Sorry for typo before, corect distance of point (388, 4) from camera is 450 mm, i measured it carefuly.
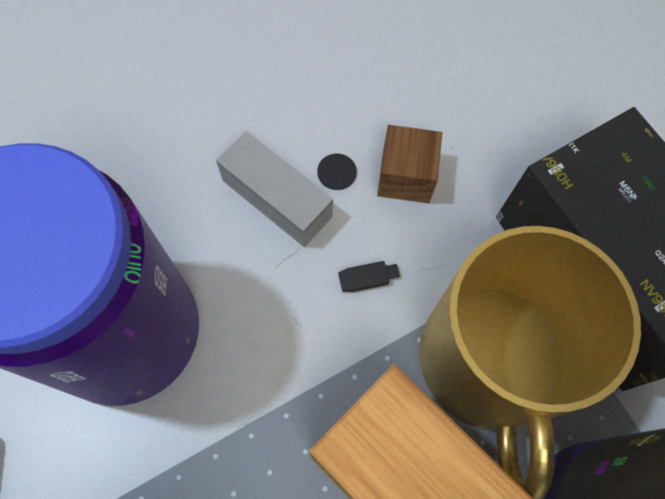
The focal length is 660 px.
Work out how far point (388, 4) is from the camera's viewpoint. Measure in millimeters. 450
